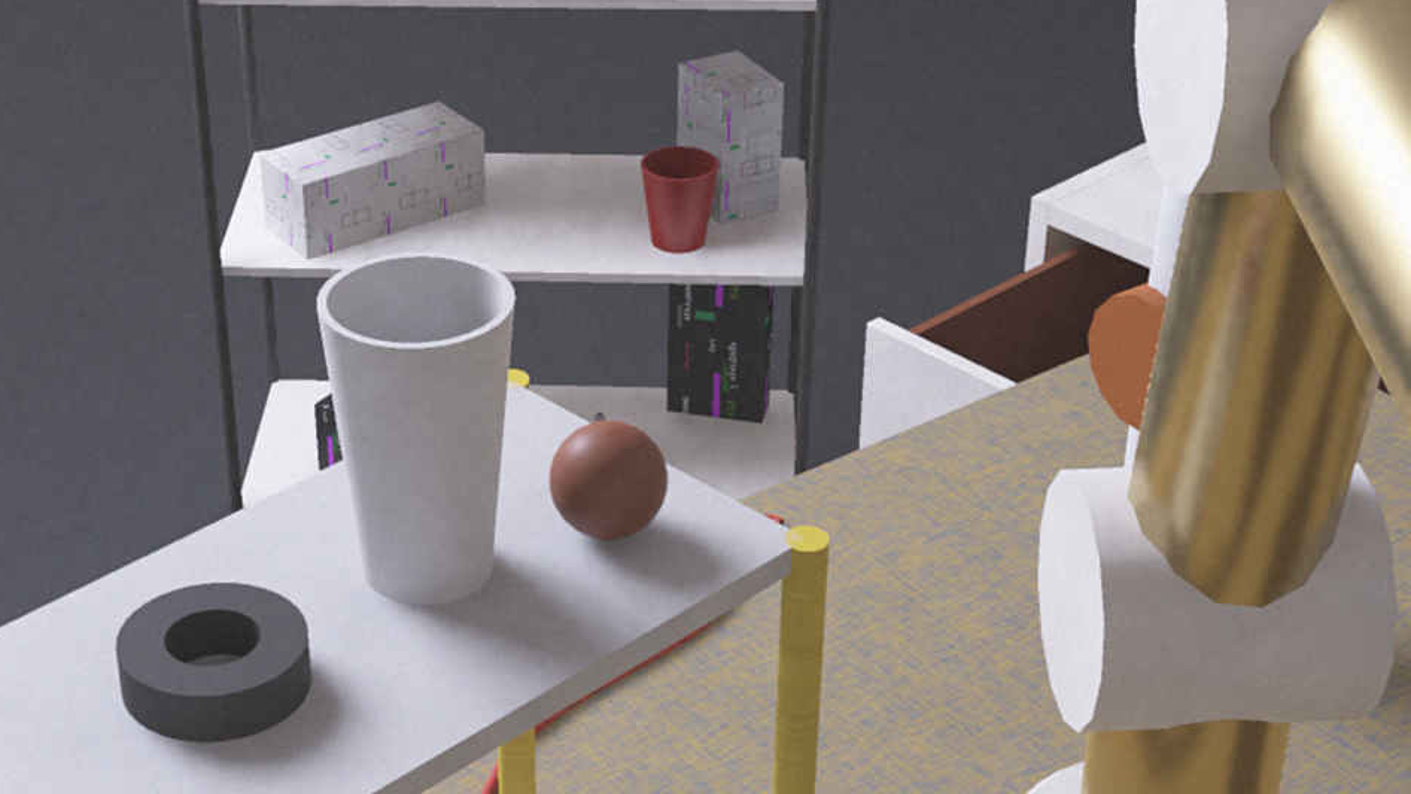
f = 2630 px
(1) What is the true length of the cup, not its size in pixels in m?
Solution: approximately 0.122 meters
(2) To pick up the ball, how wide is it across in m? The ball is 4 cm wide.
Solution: 0.04 meters
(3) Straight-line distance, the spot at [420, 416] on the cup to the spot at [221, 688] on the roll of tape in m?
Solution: approximately 0.106 meters
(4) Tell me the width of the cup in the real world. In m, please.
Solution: approximately 0.053 meters
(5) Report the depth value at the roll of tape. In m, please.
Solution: approximately 0.816 meters
